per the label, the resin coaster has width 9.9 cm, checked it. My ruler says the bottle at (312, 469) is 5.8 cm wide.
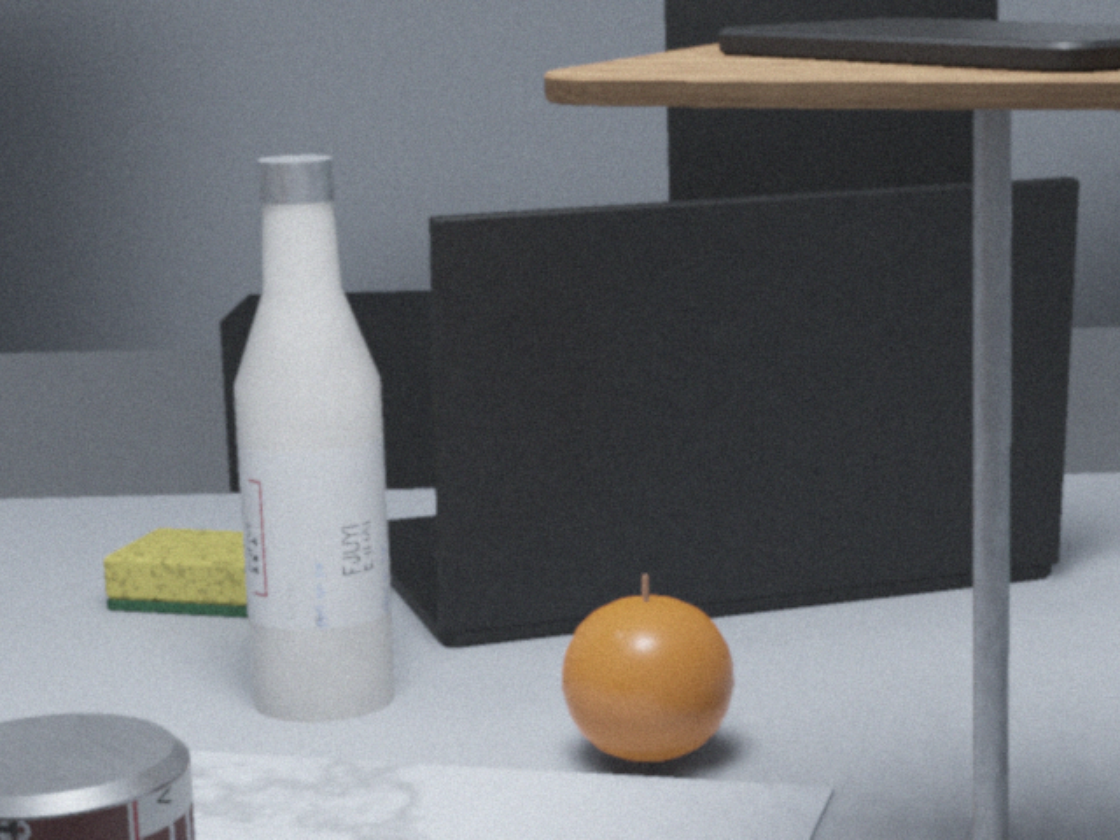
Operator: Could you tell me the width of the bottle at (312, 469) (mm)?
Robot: 58 millimetres
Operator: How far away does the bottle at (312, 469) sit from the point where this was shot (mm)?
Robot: 993 millimetres
